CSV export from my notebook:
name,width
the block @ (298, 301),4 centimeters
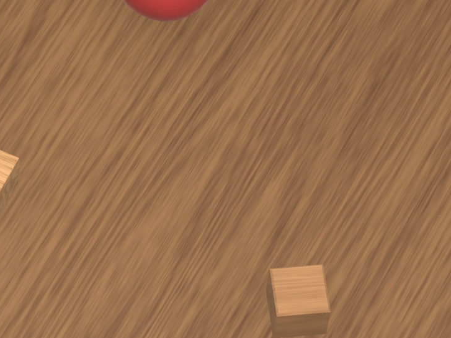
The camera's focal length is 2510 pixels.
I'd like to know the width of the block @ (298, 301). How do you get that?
Real size = 4.0 cm (your figure)
No estimate is needed, so the answer is 4.0 cm.
